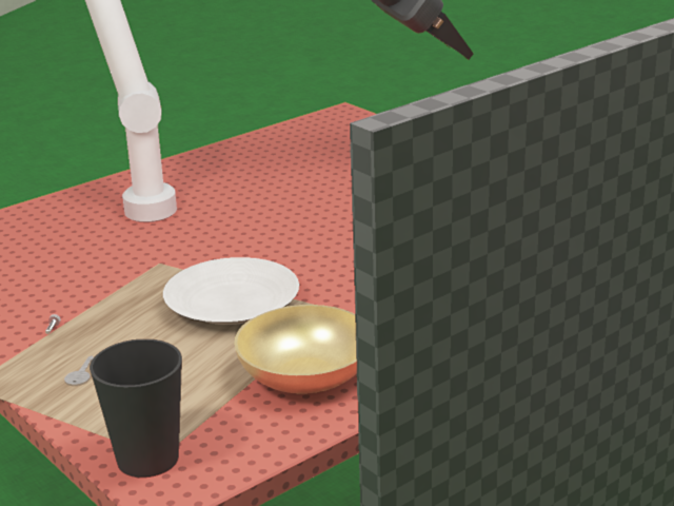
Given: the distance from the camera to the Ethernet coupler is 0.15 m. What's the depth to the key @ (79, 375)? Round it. Depth: 1.35 m.
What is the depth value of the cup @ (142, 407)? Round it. Roughly 1.13 m from the viewpoint.
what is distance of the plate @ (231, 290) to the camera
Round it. Somewhere near 1.52 m.
